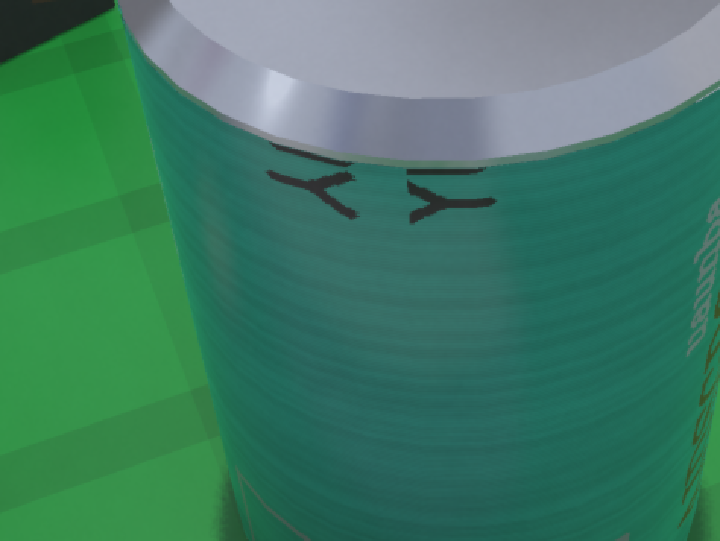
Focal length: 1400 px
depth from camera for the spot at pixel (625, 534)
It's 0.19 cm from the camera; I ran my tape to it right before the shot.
I think there's been a mix-up: it looks like 0.186 m, not 0.19 cm.
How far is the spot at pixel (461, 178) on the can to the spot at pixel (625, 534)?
It's about 0.076 m.
